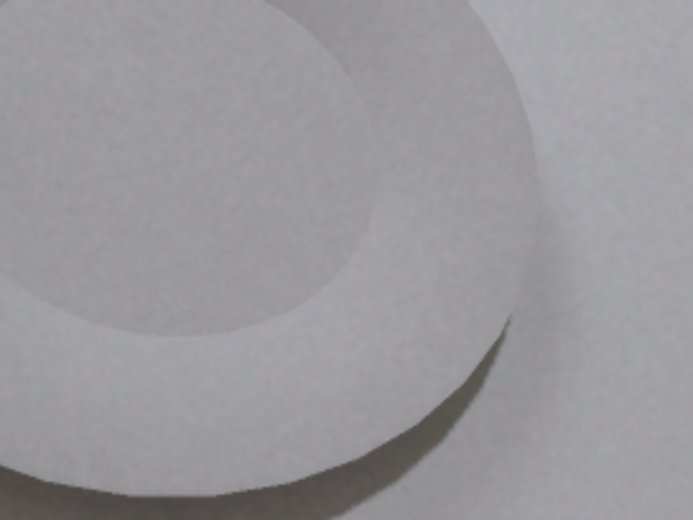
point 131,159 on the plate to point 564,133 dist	14 cm.
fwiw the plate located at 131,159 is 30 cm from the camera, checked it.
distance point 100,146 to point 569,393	15 cm.
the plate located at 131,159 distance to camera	30 cm.
